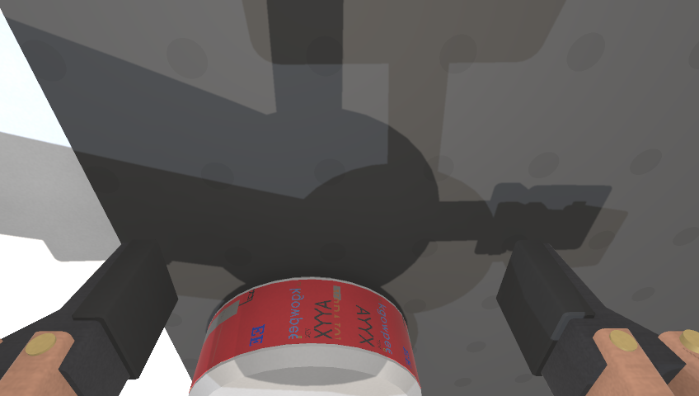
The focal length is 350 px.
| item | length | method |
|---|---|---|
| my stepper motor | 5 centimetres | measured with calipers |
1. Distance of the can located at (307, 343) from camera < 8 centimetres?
no
